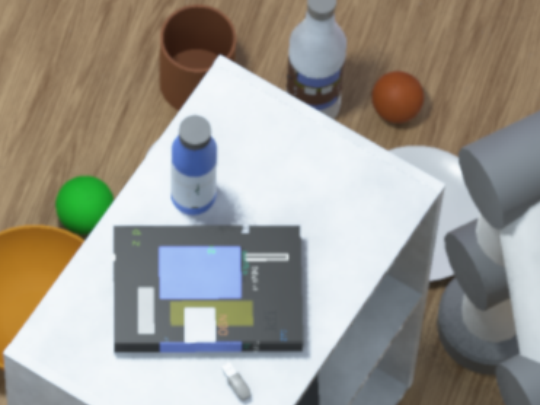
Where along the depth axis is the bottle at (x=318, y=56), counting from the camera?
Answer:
4.09 m
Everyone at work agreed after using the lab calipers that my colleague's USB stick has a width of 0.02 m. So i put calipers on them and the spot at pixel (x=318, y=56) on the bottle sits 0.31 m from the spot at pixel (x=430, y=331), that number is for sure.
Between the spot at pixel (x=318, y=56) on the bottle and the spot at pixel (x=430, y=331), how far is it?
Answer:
0.31 m
